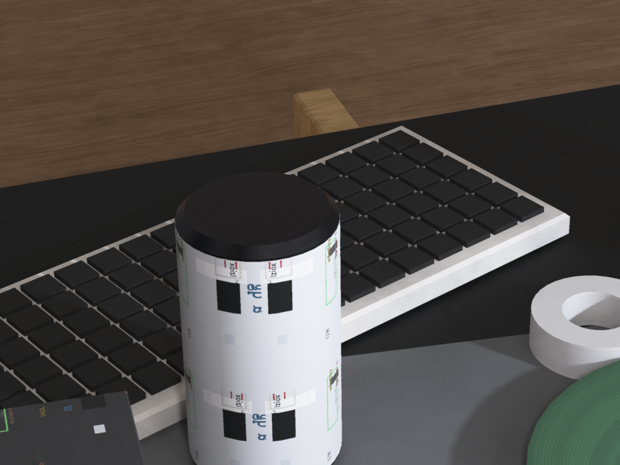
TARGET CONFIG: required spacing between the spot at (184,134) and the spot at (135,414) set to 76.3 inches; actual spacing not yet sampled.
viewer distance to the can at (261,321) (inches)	27.6
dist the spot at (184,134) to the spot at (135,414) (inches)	86.8
